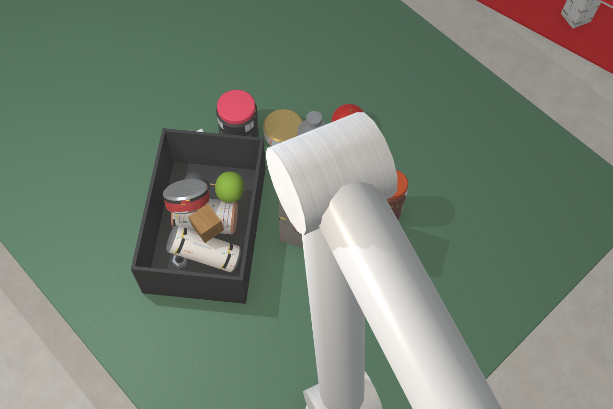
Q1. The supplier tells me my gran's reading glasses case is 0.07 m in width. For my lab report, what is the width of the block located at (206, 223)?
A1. The width across the block located at (206, 223) works out to 0.05 m.

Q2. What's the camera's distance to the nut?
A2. The camera is separated from the nut by 1.43 m.

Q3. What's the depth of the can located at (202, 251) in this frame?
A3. The distance from the camera to the can located at (202, 251) is 1.38 m.

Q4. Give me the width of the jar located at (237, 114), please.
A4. Width-wise, the jar located at (237, 114) comes in at 0.08 m.

